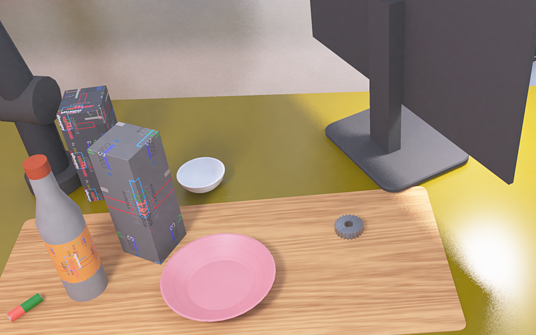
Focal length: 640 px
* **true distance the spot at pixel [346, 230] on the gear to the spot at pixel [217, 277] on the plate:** 20.1 cm
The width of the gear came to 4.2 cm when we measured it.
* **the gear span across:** 4.2 cm
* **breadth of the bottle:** 5.8 cm
